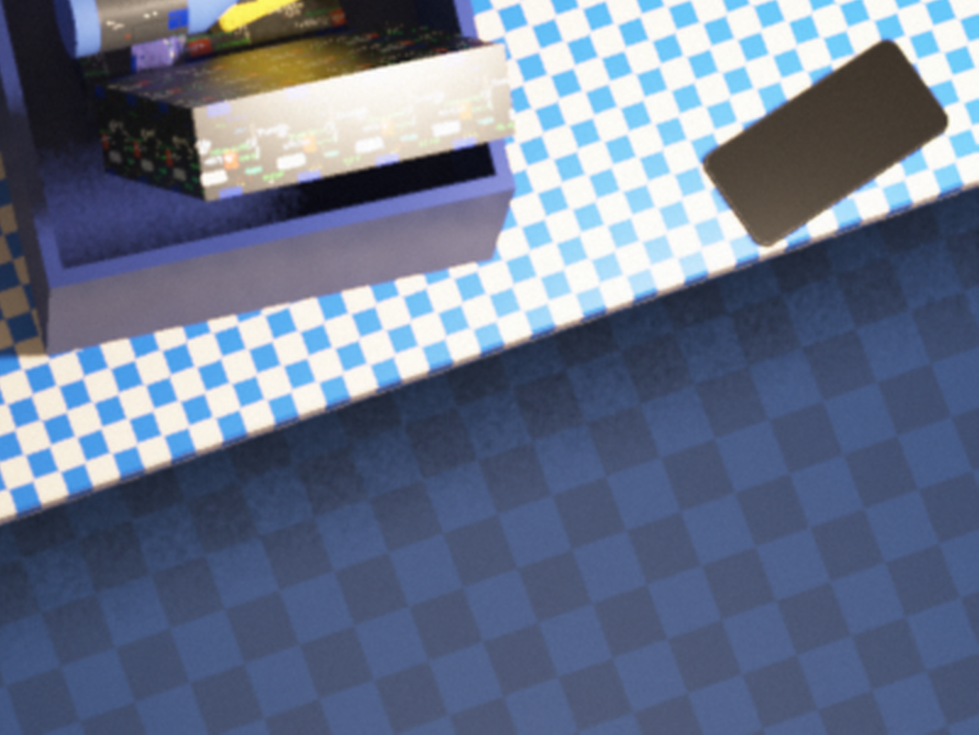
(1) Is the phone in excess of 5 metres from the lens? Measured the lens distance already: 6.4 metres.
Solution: Yes
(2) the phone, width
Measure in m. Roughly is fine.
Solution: 0.1 metres
